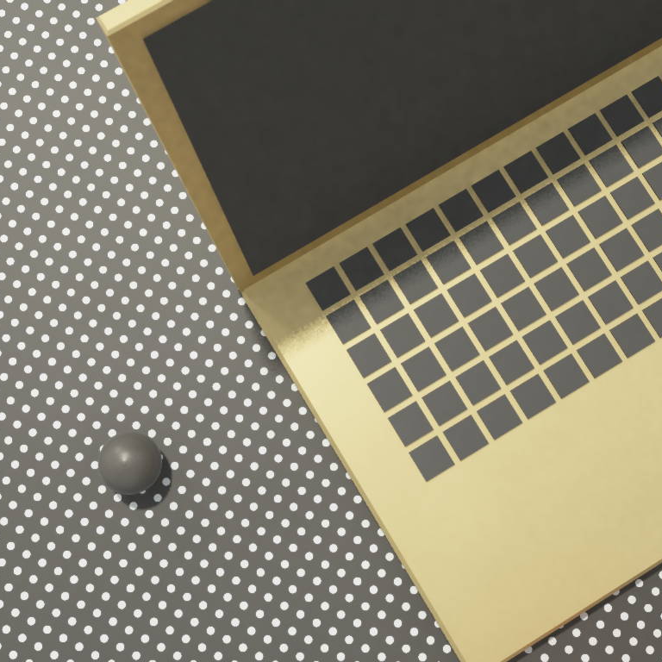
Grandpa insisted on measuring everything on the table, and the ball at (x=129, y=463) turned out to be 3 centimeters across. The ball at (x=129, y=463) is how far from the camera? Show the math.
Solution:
Actual span ≈ 3.0 cm, as given
Opposite edges: (98, 462), (161, 462)
Apparent span = 161 − 98 = 63 px
Focal length ≈ 950 px
Depth = focal length × actual span ÷ apparent span = 950 × 3.0 ÷ 63 = 45.2 cm
